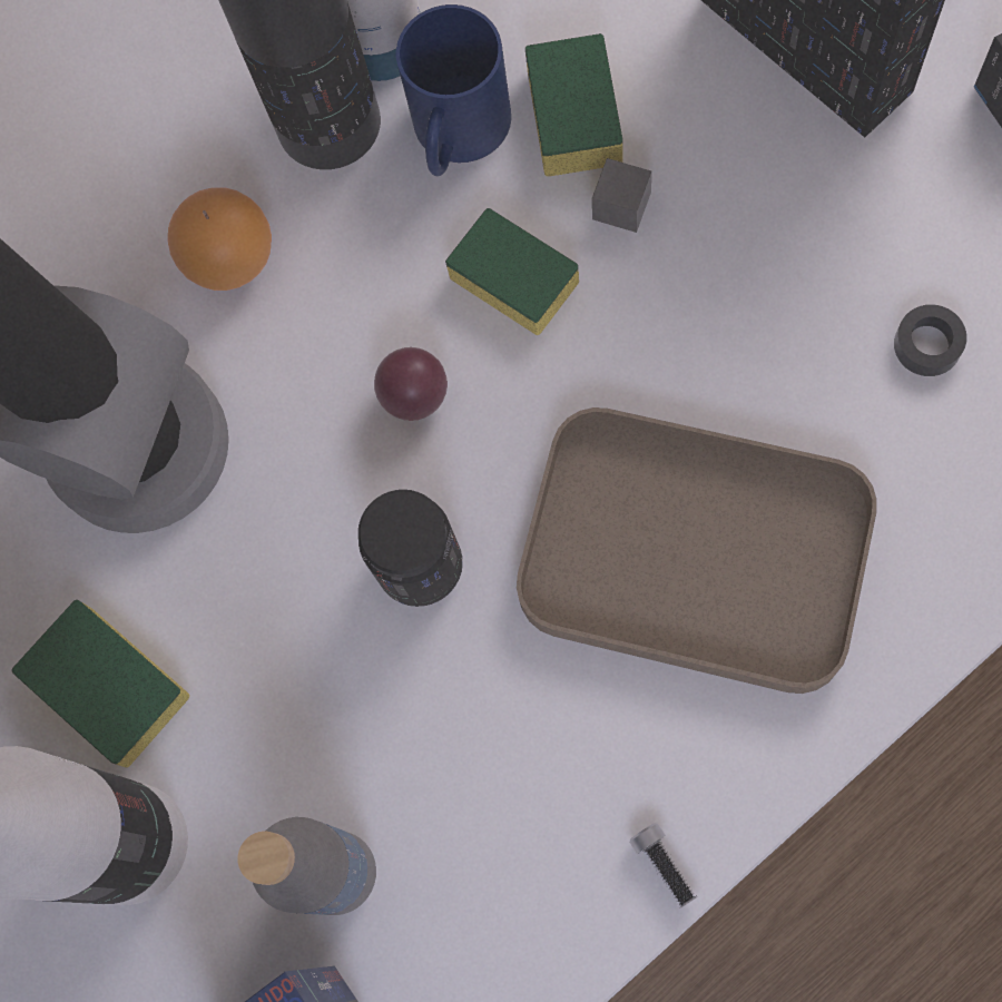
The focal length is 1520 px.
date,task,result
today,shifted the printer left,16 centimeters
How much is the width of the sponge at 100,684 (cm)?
About 7.3 centimeters.

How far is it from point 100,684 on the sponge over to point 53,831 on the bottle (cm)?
About 25.3 centimeters.

